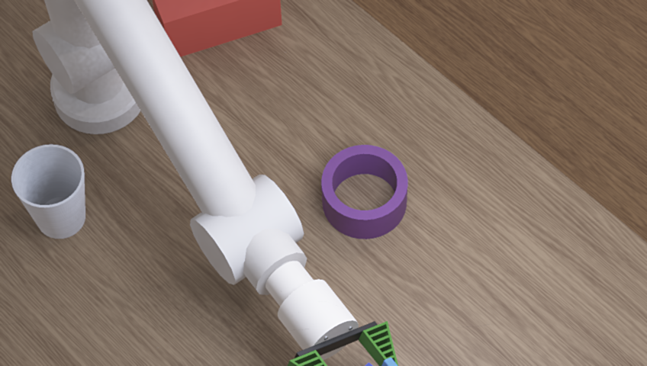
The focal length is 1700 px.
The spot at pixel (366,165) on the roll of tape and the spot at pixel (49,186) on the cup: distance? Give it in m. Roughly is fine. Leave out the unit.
0.4
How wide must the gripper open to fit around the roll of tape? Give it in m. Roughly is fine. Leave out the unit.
0.1
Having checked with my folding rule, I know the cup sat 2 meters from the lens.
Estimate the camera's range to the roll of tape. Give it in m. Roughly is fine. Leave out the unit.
2
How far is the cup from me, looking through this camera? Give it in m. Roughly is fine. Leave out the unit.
2
